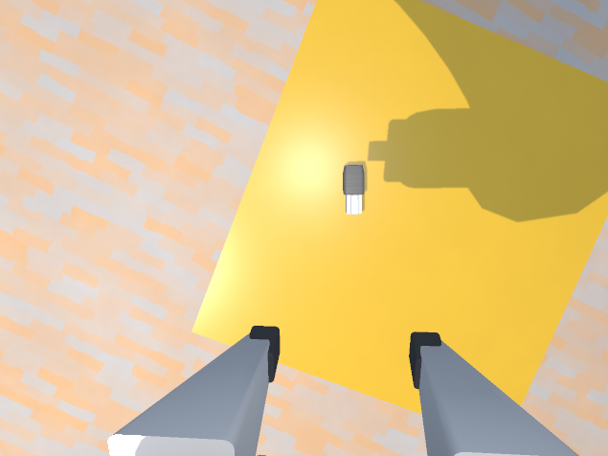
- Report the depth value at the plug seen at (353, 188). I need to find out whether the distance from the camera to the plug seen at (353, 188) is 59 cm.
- 40.9 cm
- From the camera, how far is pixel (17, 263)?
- 42.1 cm
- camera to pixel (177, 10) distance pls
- 40 cm
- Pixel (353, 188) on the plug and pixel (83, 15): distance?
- 23.5 cm
